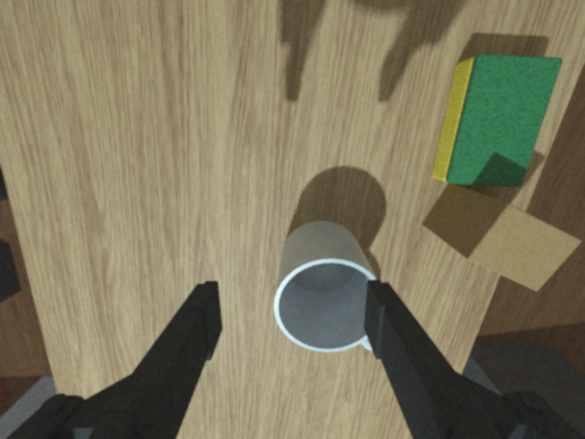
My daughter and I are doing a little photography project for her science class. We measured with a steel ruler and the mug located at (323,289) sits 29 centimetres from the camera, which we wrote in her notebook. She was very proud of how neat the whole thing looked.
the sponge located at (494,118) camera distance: 21 centimetres
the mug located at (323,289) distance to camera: 29 centimetres
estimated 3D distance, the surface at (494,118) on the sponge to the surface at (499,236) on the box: 9 centimetres
